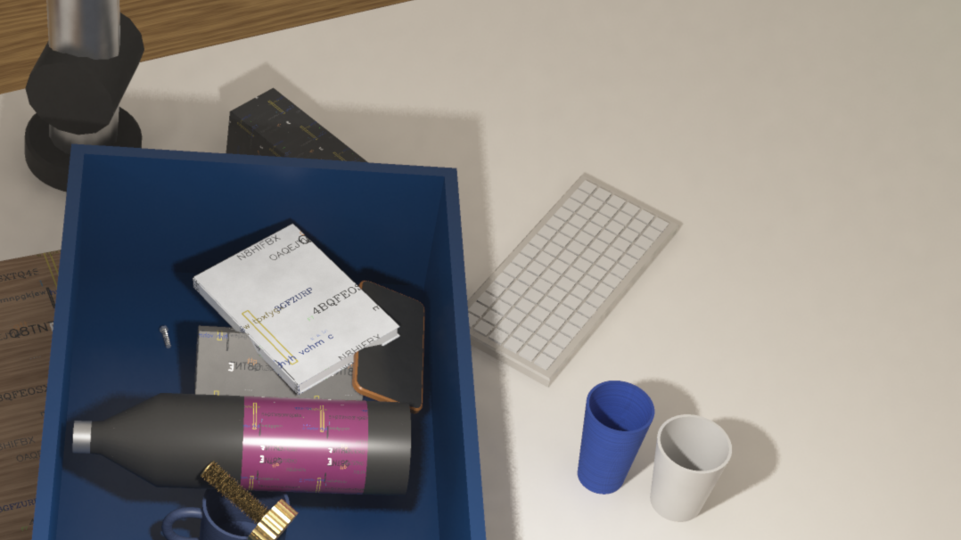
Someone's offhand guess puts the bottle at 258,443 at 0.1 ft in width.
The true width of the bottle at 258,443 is 0.3 ft.
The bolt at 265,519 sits 6.6 ft from the camera.
